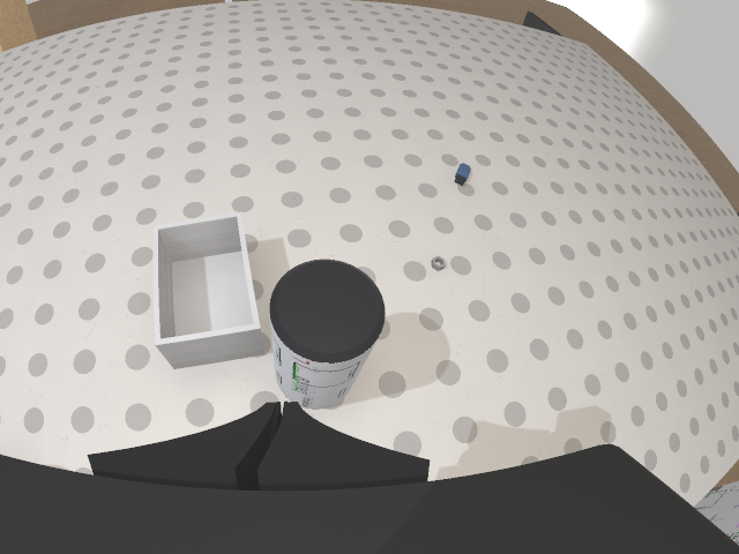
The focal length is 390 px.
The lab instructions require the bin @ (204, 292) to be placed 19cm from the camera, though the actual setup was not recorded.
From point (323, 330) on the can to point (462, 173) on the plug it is 34cm.
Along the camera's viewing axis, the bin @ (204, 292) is 33cm out.
